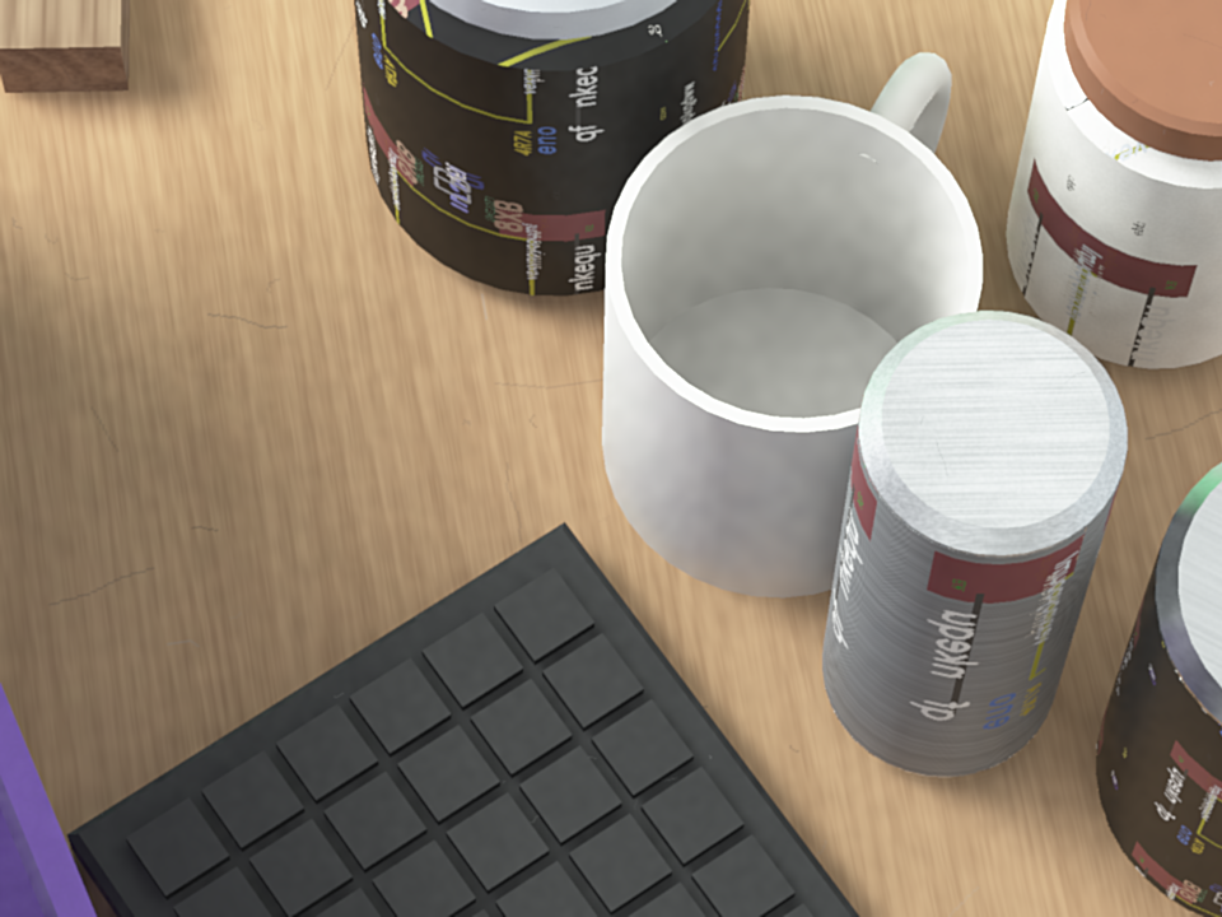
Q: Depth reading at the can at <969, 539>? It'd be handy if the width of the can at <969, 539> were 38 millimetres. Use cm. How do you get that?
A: Physical size ~ 5.1 cm
Endpoints: (844, 516), (1091, 571)
Apparent size = sqrt((1091 - 844)**2 + (571 - 516)**2) = 253 px
Focal length ~ 4150 px
Depth = focal length * physical size / apparent size = 4150 * 5.1 / 253 = 83.7 cm
